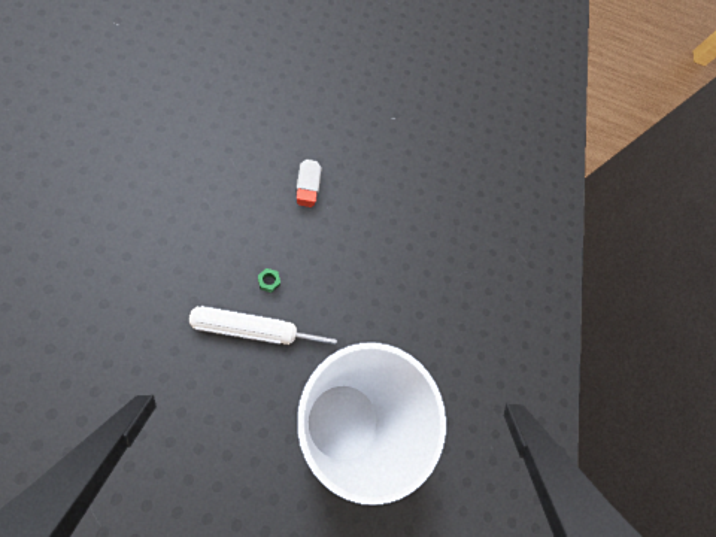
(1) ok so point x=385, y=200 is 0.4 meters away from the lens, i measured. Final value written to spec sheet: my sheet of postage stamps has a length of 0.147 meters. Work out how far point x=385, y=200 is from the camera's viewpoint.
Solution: 0.4 meters
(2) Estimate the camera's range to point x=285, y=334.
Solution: 0.323 meters
